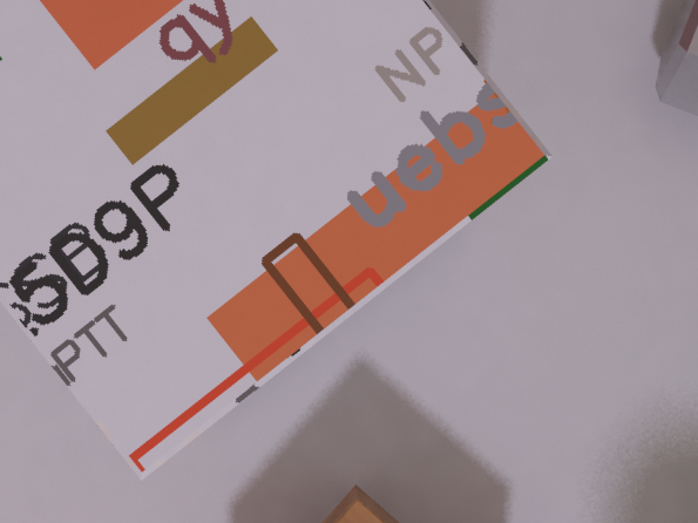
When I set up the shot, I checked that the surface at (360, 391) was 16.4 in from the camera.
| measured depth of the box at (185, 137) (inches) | 10.3 |
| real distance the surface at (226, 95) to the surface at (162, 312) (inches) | 0.9 |
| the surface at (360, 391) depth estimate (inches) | 16.4 |
